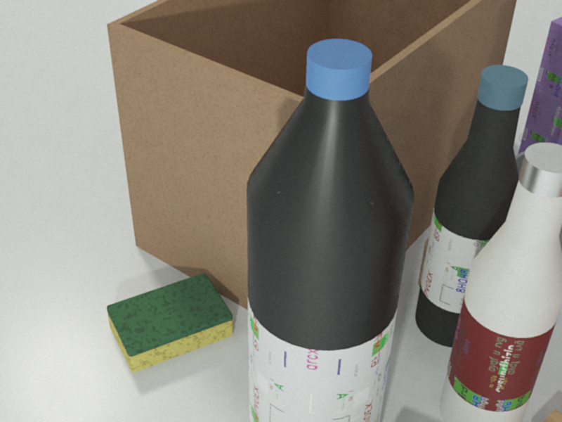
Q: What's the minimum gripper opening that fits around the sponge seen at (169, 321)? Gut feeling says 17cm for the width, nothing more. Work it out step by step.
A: Depth ≈ 63.5 cm
Endpoints: (158, 288), (183, 354)
Size in pixels = √((183 − 158)² + (354 − 288)²) = 71 px
Focal length ≈ 790 px
Real size = depth × size in pixels ÷ focal length = 63.5 × 71 ÷ 790 = 5.7 cm
